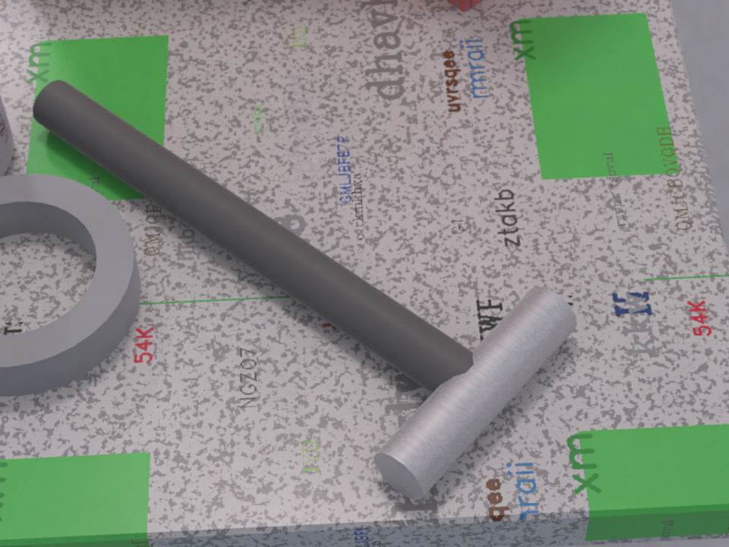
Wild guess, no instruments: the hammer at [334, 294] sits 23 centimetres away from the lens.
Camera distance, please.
around 69.9 centimetres

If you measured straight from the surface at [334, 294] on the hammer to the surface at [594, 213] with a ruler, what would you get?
around 14.1 centimetres

